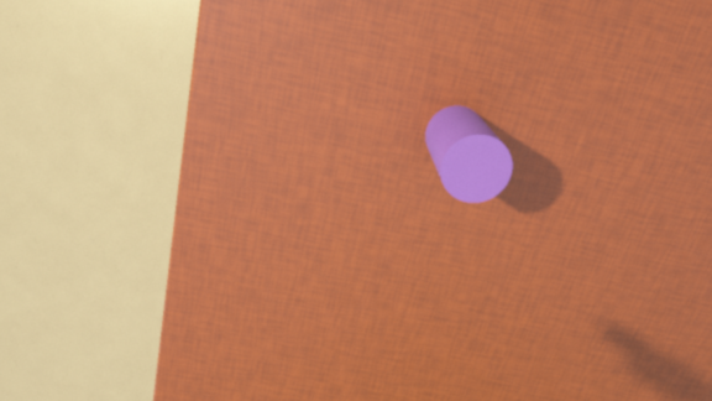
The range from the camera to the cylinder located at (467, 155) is 30 centimeters.
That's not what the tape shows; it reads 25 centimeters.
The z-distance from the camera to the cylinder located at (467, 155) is 25 centimeters.
